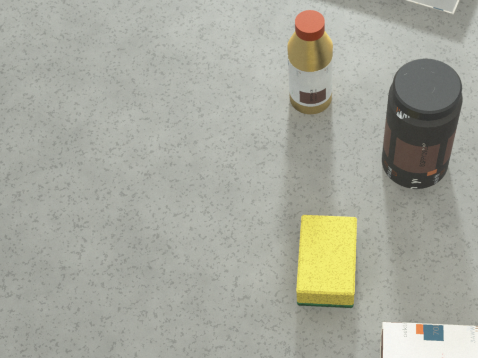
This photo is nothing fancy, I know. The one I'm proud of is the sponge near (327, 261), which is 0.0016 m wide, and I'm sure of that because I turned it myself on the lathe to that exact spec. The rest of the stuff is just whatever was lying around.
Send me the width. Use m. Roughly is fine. About 0.05 m, going by the photo. Is 0.0016 m a typo?
